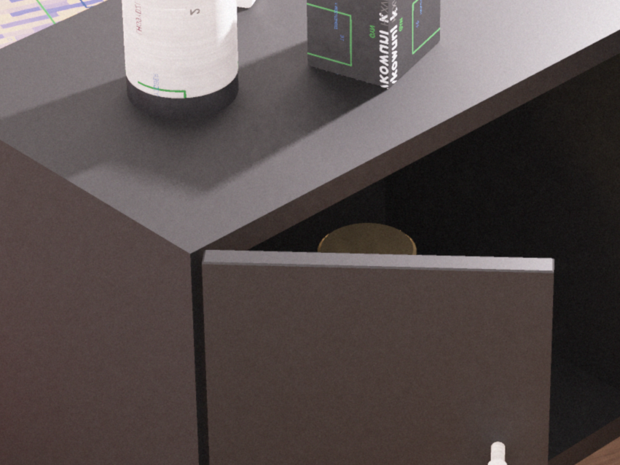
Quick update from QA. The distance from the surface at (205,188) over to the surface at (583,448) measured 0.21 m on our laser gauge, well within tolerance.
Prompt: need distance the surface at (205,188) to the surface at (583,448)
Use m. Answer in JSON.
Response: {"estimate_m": 0.21}

